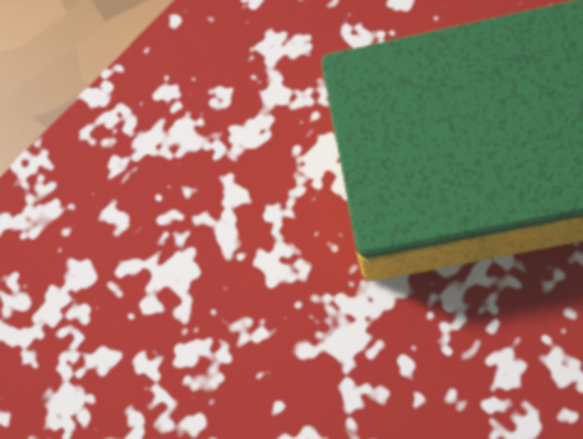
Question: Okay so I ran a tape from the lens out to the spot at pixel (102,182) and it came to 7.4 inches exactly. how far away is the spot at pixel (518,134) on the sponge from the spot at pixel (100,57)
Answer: Going straight from the spot at pixel (518,134) on the sponge to the spot at pixel (100,57) covers 4.9 inches.

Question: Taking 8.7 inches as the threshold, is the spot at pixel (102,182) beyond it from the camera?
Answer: nope

